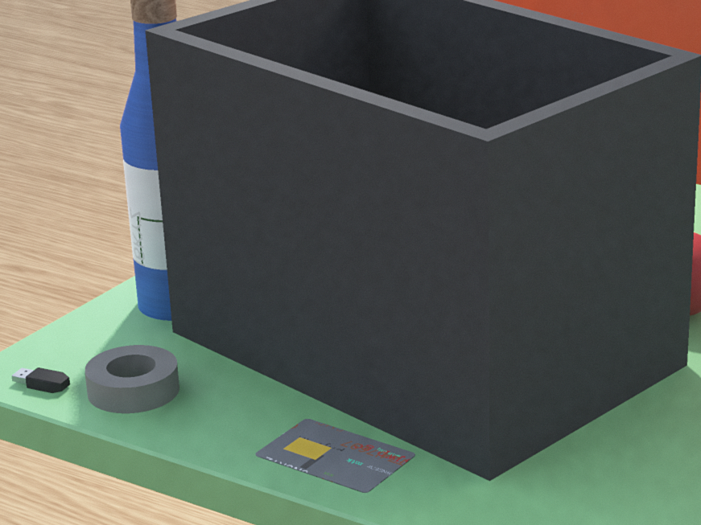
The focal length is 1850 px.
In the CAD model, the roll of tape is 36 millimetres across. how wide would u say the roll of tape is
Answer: 36 millimetres.
